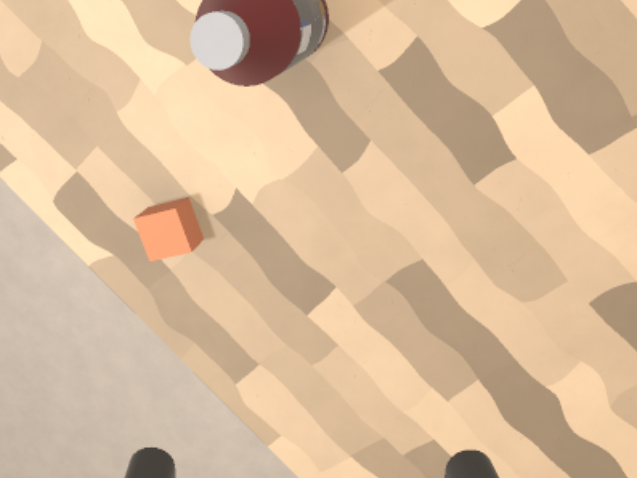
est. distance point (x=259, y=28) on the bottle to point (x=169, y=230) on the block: 23.8 centimetres
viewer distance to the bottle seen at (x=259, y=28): 36.6 centimetres
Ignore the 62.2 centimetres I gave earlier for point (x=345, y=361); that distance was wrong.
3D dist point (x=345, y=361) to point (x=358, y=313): 5.2 centimetres
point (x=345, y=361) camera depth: 60.6 centimetres
